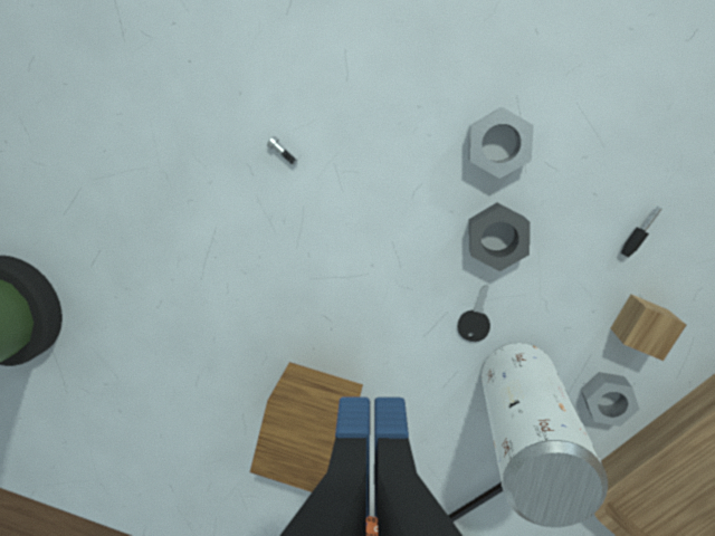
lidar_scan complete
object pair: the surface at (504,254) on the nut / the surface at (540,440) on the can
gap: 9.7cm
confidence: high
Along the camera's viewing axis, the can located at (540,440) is 20.3cm out.
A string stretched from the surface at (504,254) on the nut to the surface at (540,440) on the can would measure 9.7cm.
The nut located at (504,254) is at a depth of 26.8cm.
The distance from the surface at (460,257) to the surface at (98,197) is 19.9cm.
